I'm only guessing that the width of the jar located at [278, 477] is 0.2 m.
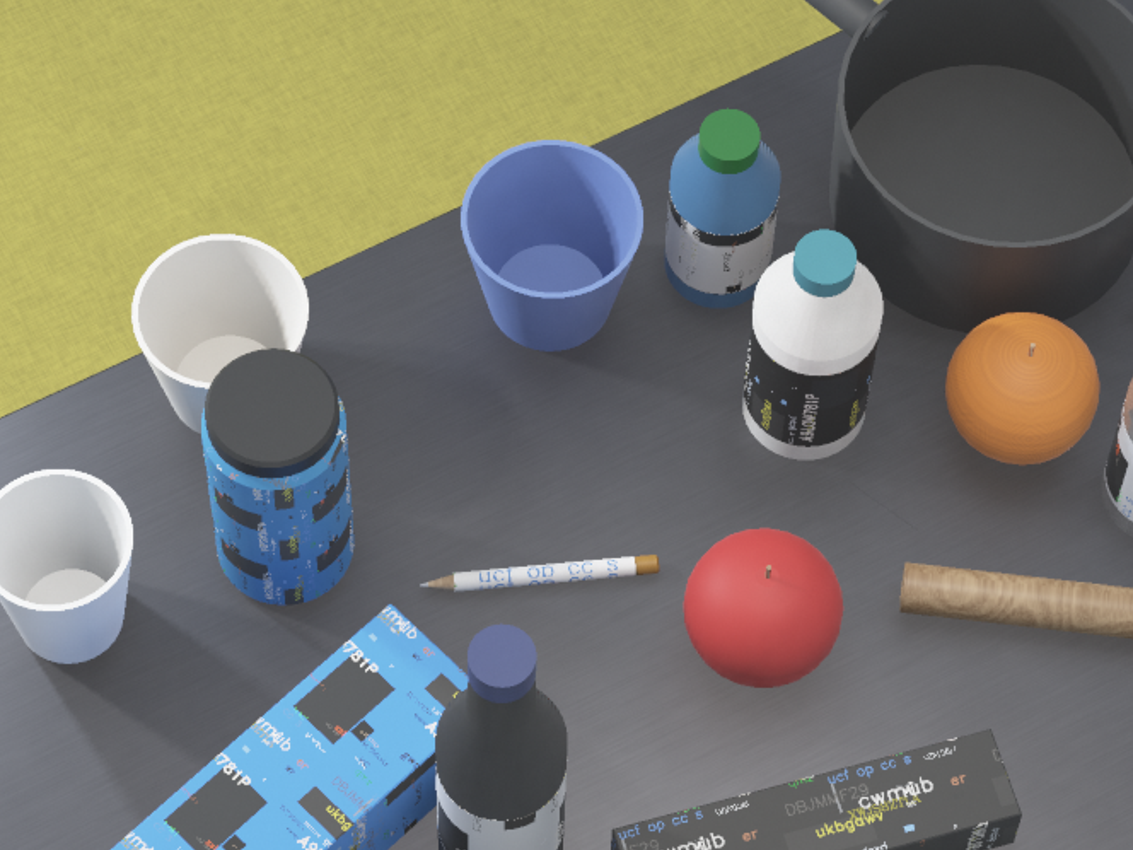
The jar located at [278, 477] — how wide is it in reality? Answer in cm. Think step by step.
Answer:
Depth ≈ 194.1 cm
Edges: (208, 482), (348, 471)
Size in the image = √((348 - 208)² + (482 - 471)²) = 140 px
Focal length ≈ 4120 px
Real size = depth · size in the image / focal length = 194.1 · 140 / 4120 = 6.6 cm
